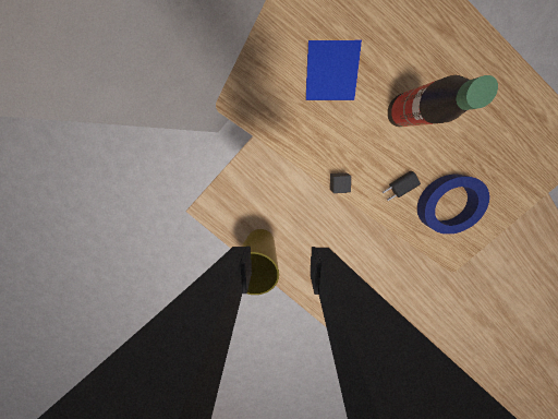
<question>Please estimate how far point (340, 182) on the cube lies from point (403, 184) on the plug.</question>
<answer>around 12 cm</answer>
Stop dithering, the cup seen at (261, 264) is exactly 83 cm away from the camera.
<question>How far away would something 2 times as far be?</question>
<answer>166 cm</answer>
